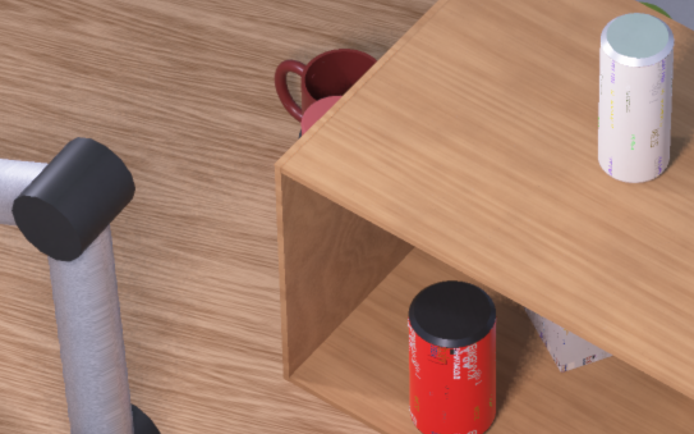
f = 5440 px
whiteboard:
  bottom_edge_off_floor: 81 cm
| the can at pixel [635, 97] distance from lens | 393 cm |
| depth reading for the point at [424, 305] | 409 cm |
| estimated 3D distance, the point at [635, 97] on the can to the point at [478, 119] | 16 cm |
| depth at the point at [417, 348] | 409 cm |
